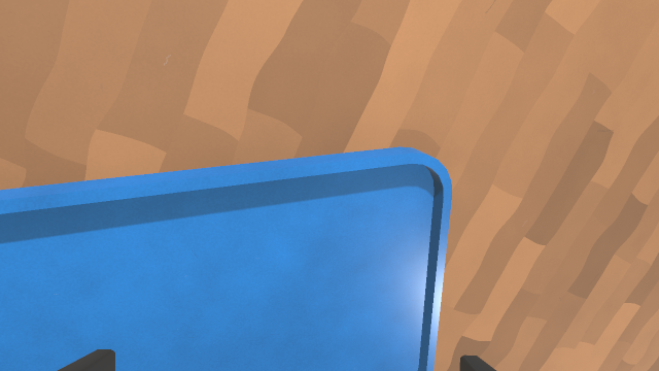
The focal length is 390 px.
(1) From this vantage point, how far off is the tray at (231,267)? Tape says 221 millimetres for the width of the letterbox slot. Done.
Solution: The distance from the camera to the tray at (231,267) is 159 millimetres.
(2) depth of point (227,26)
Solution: The range from the camera to point (227,26) is 131 millimetres.
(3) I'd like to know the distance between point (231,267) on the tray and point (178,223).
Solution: A straight line from point (231,267) on the tray to point (178,223) would be 28 millimetres long.
